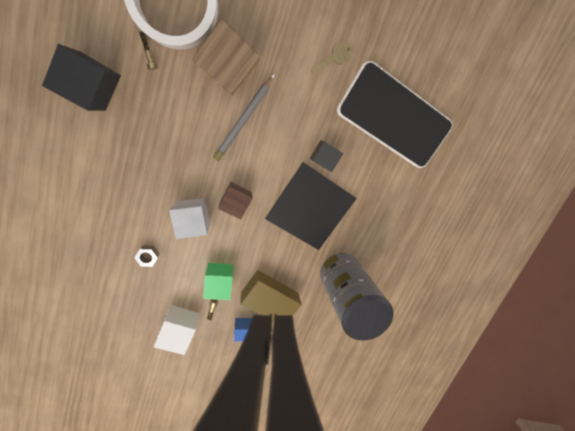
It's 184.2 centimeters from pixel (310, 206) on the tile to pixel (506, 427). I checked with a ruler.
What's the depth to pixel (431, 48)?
33.1 centimeters
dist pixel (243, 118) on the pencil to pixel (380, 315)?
24.7 centimeters
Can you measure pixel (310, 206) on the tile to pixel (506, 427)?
184.2 centimeters
